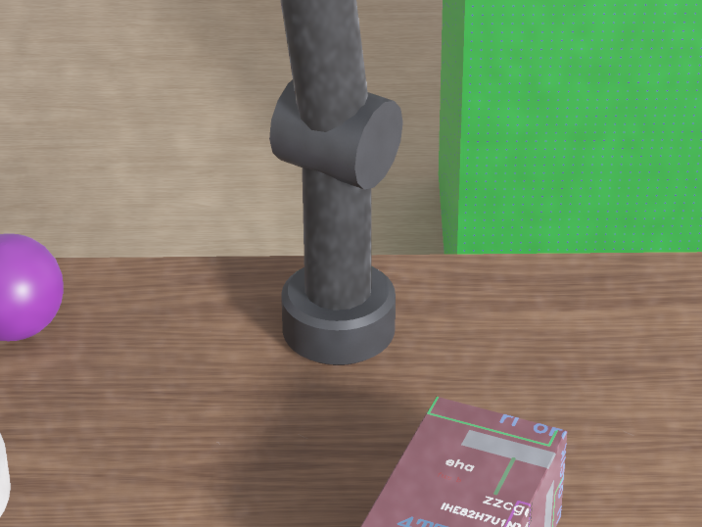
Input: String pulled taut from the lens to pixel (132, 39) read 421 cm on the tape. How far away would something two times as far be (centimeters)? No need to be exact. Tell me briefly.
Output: Going by the figure you gave, it's 842 cm.
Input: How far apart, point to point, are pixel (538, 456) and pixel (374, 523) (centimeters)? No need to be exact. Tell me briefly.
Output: I get 14 cm.
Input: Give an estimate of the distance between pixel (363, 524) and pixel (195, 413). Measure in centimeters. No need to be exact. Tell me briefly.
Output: I get 27 cm.
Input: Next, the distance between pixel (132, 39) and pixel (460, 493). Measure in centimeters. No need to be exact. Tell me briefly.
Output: 285 cm
